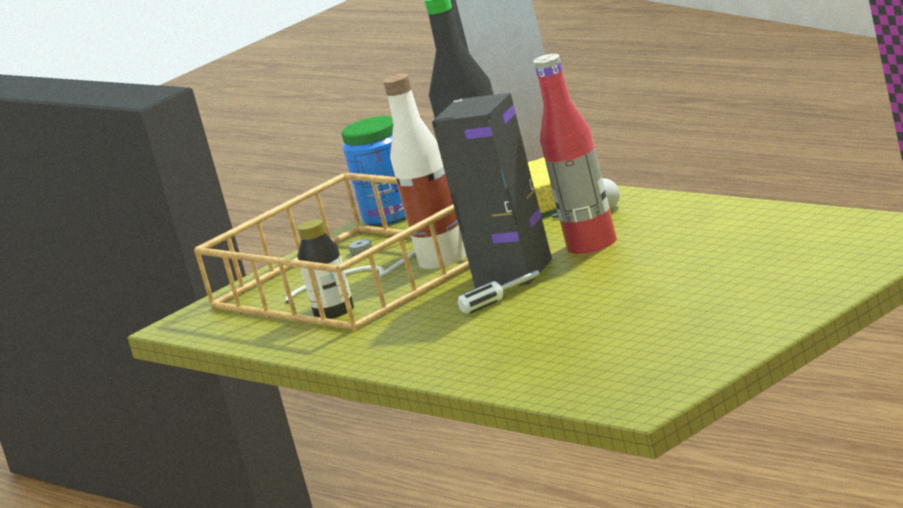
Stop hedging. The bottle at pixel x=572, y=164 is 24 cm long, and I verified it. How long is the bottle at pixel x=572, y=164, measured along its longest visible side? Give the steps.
Physical size ~ 24.0 cm (your figure)
There's nothing to calculate: the length is 24.0 cm.
